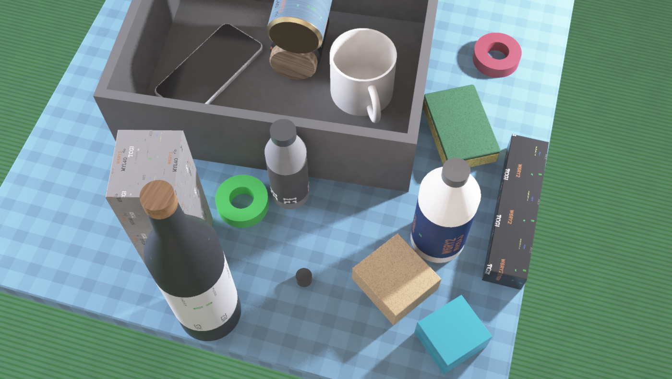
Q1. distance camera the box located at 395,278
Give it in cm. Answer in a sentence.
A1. It's 88.9 cm away.

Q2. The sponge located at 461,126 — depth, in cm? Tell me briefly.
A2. Roughly 99.9 cm from the viewpoint.

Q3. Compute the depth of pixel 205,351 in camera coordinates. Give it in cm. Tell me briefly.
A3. Roughly 182.9 cm from the viewpoint.

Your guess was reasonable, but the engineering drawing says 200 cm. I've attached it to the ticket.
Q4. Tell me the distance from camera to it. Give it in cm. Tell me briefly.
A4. 200 cm.

